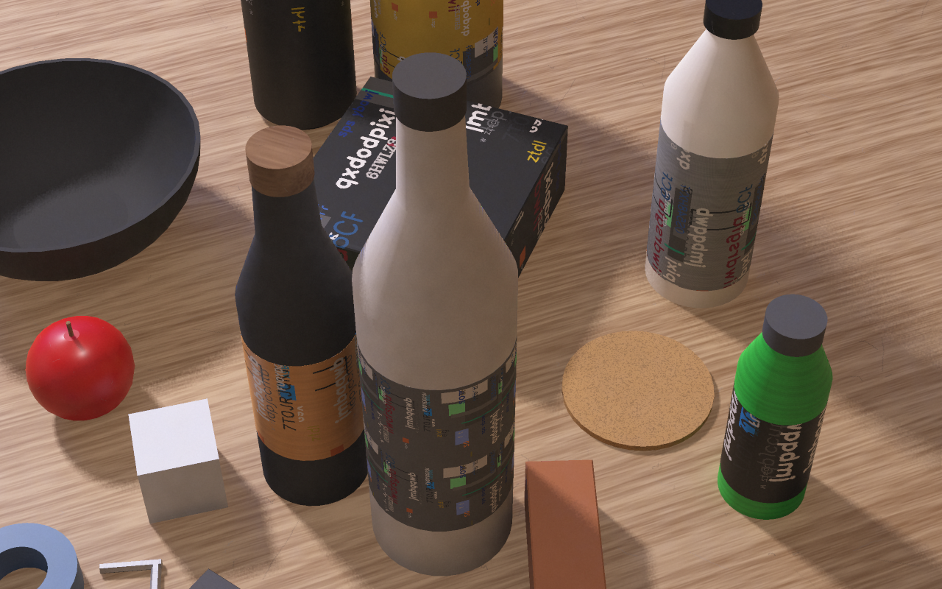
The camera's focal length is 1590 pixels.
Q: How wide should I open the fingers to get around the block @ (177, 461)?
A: Roughly 4.2 centimetres.
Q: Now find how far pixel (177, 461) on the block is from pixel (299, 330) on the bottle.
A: roughly 12.1 centimetres
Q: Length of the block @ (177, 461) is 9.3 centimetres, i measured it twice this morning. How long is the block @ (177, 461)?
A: 9.3 centimetres end to end.
